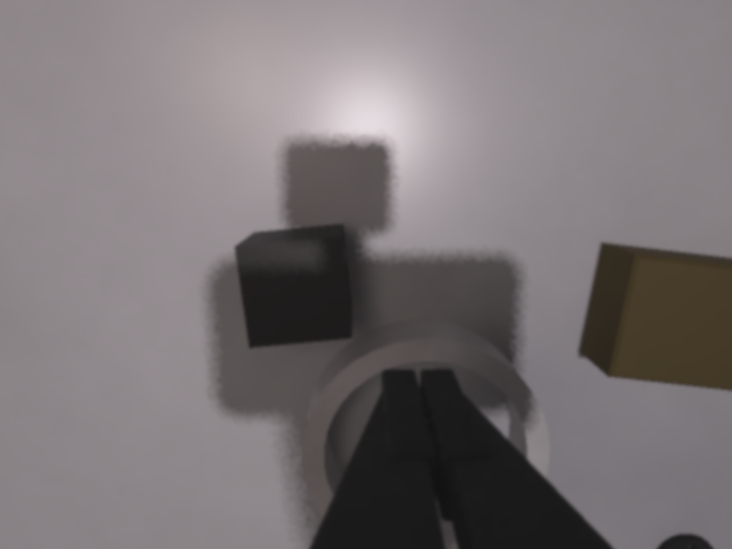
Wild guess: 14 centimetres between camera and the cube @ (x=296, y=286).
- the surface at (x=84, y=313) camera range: 21 centimetres
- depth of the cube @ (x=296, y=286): 18 centimetres
